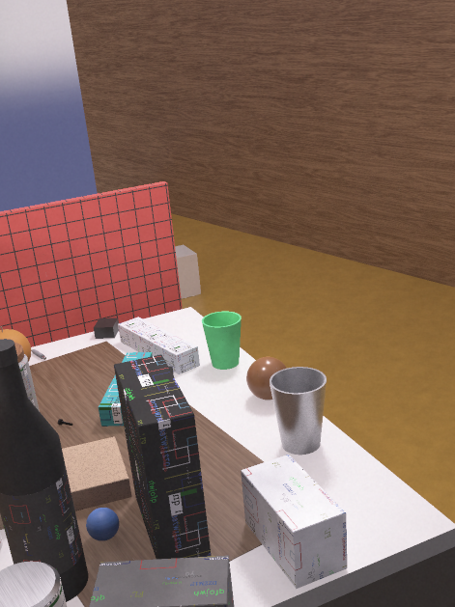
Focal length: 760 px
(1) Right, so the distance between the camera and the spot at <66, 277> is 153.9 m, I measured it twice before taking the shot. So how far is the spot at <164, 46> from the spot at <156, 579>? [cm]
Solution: 463.1 centimetres
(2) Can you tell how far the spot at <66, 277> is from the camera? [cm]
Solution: About 153.9 centimetres, going by the photo. Is 153.9 m a typo?
